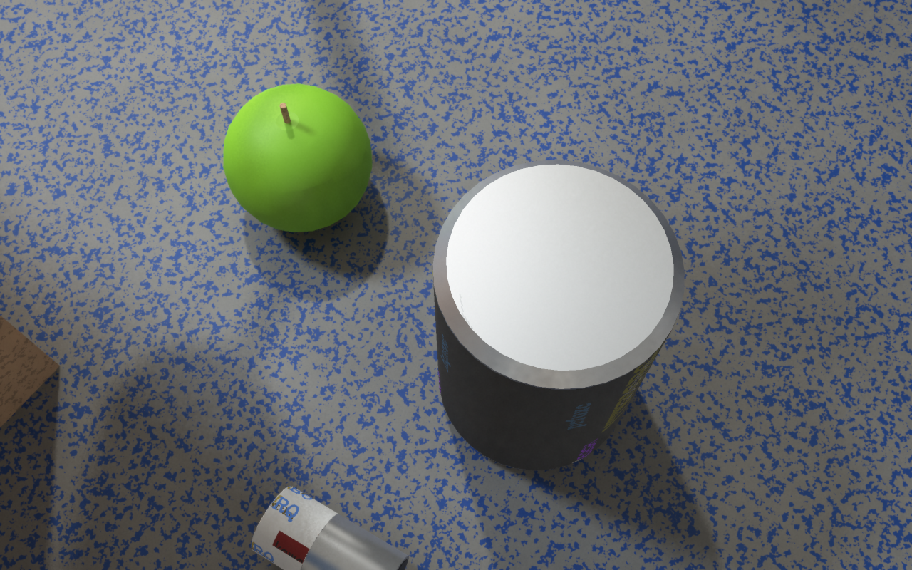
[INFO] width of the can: 0.071 metres.
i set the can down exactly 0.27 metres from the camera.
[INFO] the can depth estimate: 0.27 metres.
